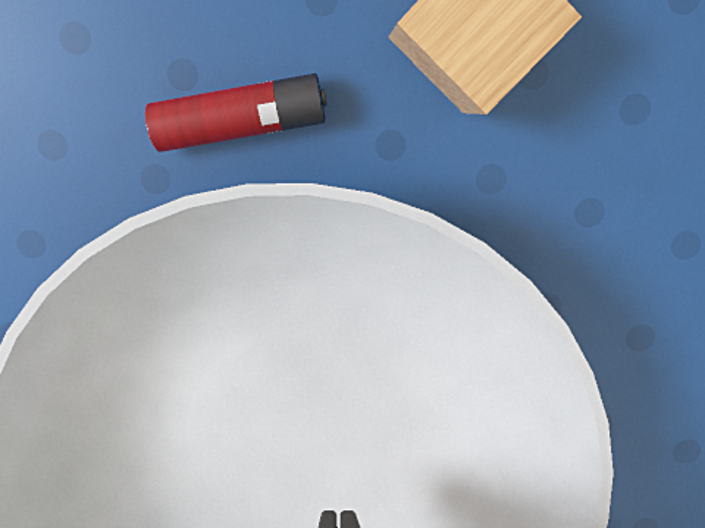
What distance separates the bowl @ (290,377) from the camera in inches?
The camera is 8 inches from the bowl @ (290,377).
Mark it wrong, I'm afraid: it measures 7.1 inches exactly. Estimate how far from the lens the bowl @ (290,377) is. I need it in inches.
Depth: 7.1 inches.
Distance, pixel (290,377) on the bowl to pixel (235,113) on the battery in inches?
It comes to 3 inches.
